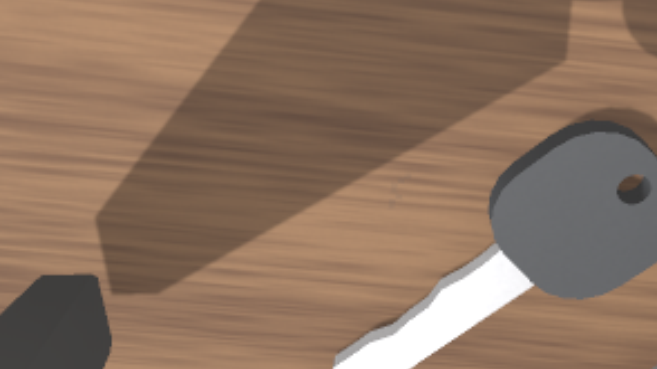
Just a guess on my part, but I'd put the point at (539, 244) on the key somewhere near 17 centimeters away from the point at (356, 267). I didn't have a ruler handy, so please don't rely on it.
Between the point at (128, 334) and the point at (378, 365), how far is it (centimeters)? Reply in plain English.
A straight line from the point at (378, 365) to the point at (128, 334) would be 3.3 centimeters long.

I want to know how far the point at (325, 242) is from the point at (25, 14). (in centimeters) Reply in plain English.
As the crow flies, the point at (325, 242) to the point at (25, 14) is 4.2 centimeters.

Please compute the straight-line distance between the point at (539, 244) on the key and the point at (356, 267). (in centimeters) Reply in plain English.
Taking depth into account, the point at (539, 244) on the key and the point at (356, 267) are 2.3 centimeters apart.

